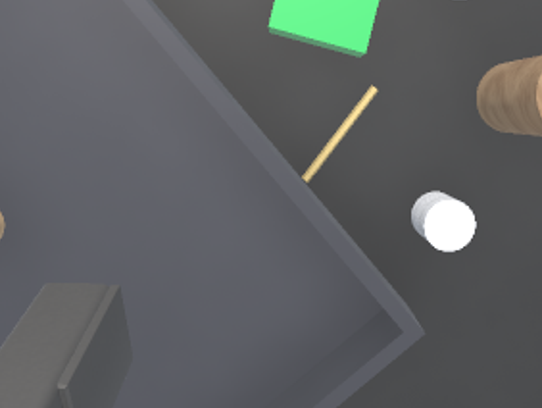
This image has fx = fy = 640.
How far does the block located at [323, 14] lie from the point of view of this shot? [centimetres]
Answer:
Approximately 31 centimeters
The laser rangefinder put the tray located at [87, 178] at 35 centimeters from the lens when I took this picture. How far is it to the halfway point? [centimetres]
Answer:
17.5 centimeters
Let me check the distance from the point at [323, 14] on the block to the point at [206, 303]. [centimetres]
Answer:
Approximately 16.6 centimeters
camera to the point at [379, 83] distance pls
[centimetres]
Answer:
Approximately 34.2 centimeters
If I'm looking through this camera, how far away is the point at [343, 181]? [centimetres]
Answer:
Approximately 35.1 centimeters
